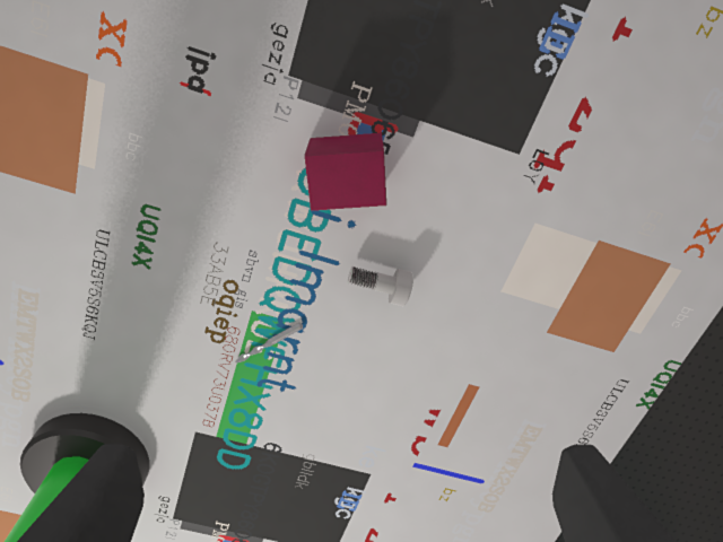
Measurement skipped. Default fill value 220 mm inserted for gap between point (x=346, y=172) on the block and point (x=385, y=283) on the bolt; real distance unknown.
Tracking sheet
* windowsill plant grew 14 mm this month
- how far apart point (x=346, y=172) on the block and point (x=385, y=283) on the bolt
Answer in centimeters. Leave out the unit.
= 8.5
